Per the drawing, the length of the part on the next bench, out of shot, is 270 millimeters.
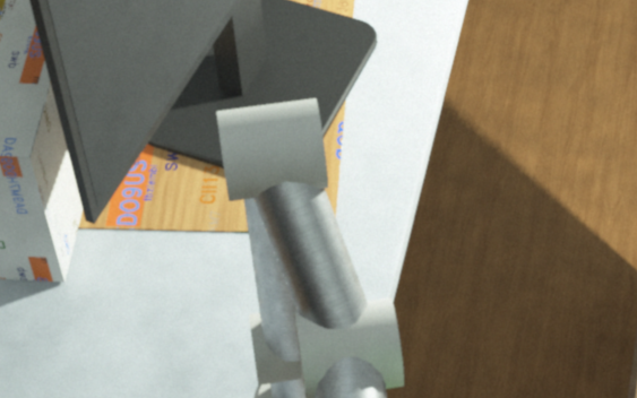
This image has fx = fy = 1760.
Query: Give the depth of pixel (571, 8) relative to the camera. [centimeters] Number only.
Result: 304.6
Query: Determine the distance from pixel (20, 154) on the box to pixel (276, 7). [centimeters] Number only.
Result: 40.7
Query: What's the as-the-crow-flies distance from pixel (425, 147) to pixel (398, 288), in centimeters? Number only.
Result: 104.4
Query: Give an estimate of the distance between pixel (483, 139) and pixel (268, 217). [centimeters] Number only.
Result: 181.2
